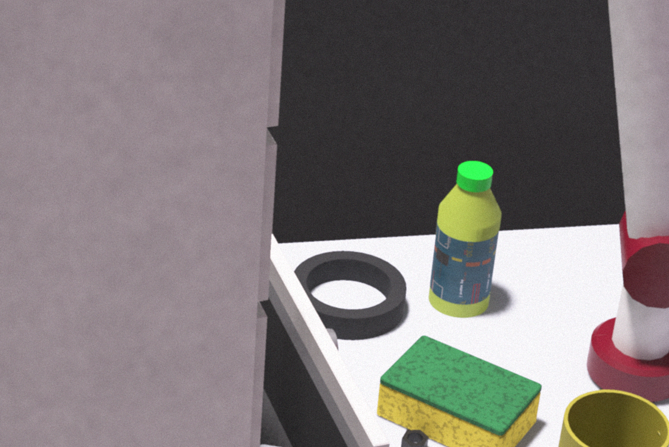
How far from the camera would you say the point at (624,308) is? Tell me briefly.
1.44 metres or so.

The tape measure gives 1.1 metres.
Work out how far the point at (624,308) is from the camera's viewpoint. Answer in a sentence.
You said it's 1.1 metres.

